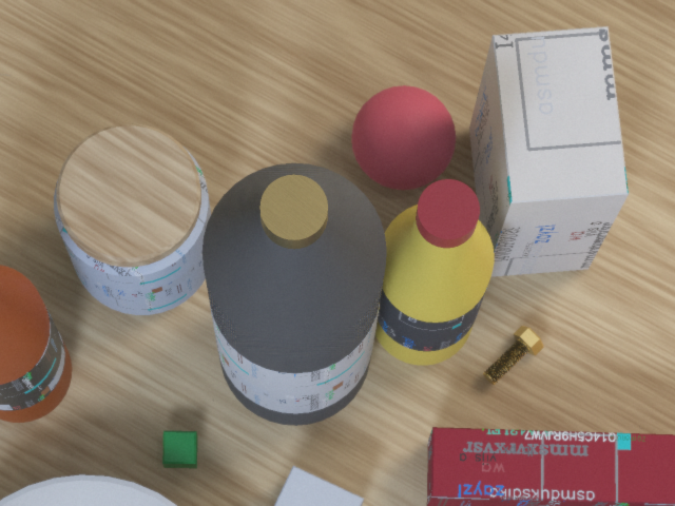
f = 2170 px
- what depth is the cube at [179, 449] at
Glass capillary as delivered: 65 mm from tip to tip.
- Looks like 1223 mm.
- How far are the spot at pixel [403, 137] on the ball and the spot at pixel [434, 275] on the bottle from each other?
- Just about 155 mm.
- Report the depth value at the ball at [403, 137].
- Roughly 1228 mm.
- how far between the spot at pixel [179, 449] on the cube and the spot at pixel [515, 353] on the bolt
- 200 mm
